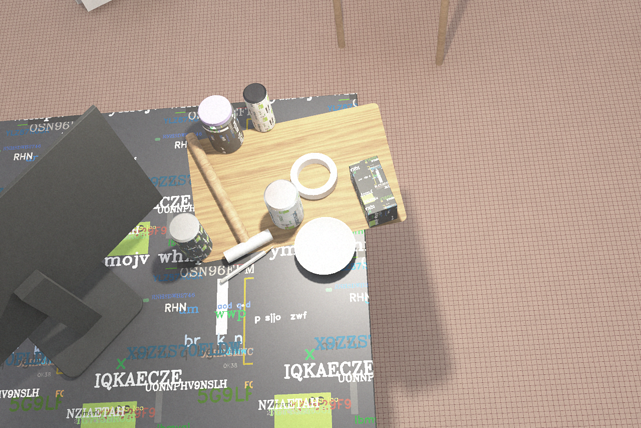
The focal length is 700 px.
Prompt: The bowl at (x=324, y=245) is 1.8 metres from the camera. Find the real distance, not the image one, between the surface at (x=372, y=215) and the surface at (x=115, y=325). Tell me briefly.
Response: Straight line: 0.706 metres.

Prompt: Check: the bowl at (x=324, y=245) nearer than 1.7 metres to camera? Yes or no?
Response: No

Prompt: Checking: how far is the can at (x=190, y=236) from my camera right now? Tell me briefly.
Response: 1.693 metres.

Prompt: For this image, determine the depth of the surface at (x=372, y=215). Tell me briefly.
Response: Depth: 1.743 metres.

